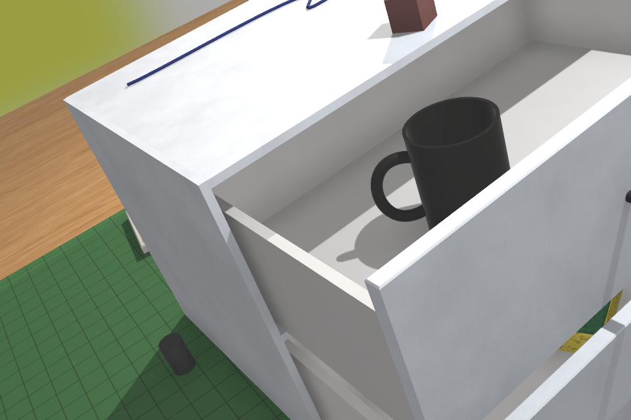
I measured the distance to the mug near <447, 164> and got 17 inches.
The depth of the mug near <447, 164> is 17 inches.
